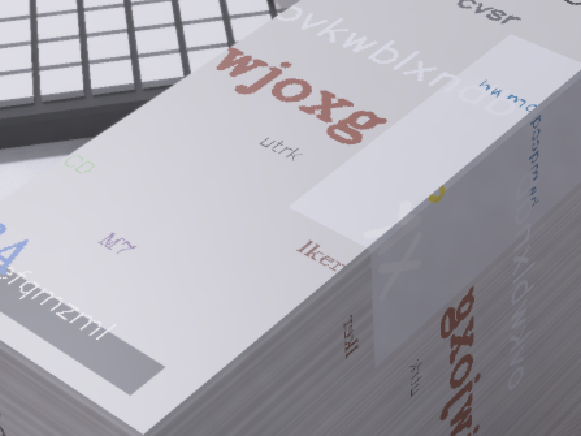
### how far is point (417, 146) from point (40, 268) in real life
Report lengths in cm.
6.9 cm

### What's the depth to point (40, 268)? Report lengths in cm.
25.6 cm

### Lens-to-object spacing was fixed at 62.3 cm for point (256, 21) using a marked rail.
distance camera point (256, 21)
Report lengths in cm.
62.3 cm

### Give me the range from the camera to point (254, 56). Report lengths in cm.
29.8 cm

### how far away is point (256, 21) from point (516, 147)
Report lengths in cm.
35.4 cm

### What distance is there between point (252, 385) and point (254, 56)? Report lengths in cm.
7.9 cm

